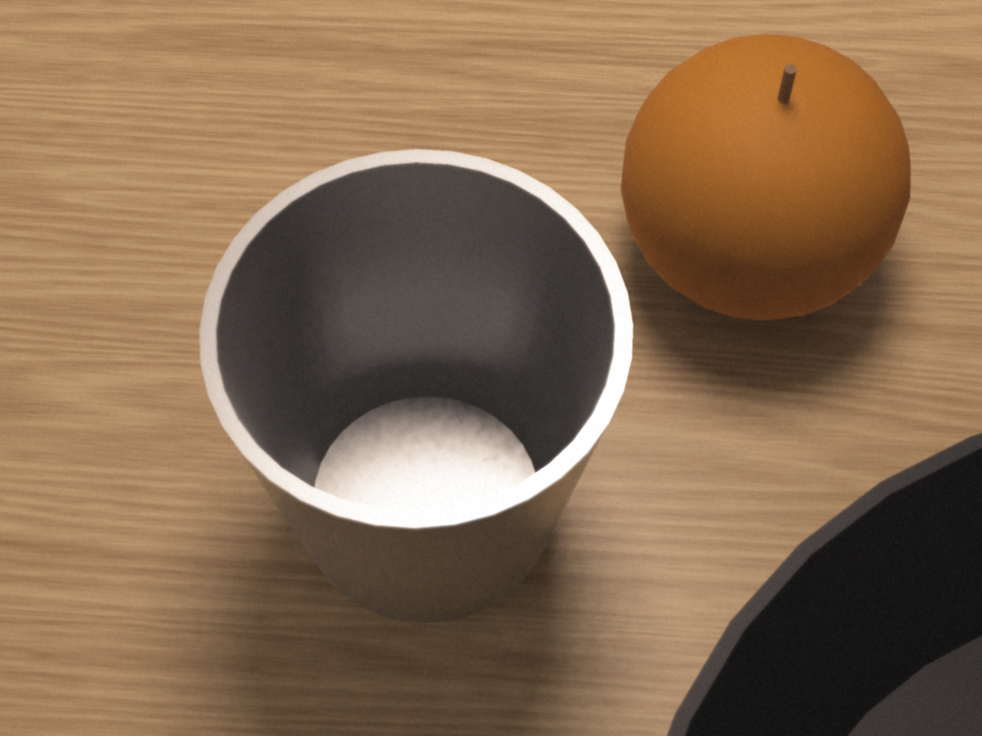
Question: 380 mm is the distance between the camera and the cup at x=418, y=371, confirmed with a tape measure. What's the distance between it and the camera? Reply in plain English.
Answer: 380 mm from the camera.

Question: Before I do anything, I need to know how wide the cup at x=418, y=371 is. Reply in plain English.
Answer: 73 mm

